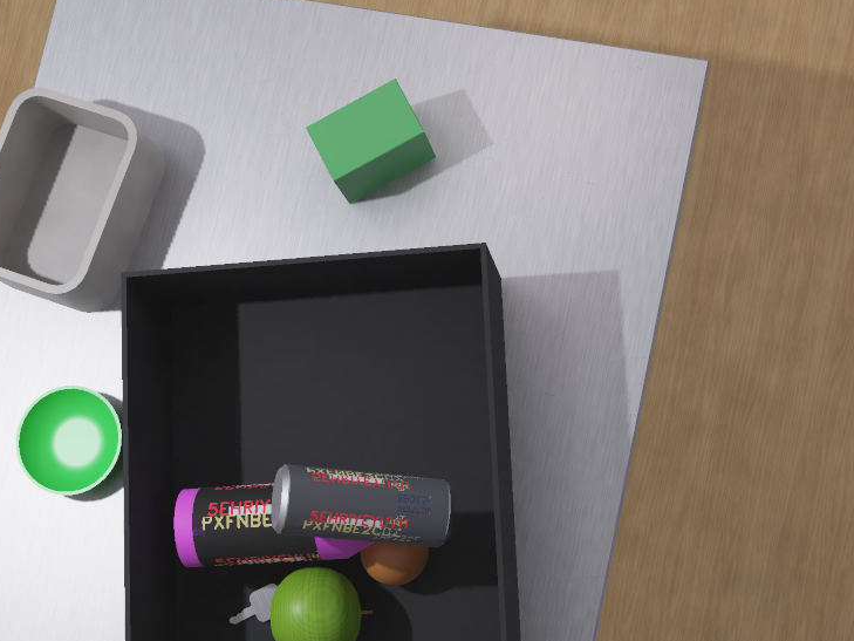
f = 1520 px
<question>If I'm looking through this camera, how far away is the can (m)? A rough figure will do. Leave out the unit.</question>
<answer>1.15</answer>
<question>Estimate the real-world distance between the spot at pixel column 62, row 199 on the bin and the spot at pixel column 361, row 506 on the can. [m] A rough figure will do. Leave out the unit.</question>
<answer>0.46</answer>
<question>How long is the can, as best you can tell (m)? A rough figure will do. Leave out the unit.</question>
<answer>0.14</answer>
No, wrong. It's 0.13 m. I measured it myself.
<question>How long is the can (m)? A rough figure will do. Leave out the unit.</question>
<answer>0.13</answer>
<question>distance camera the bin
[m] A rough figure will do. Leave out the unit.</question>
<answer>1.3</answer>
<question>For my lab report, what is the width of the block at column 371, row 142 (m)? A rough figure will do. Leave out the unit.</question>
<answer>0.08</answer>
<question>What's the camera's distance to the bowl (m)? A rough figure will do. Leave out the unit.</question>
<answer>1.27</answer>
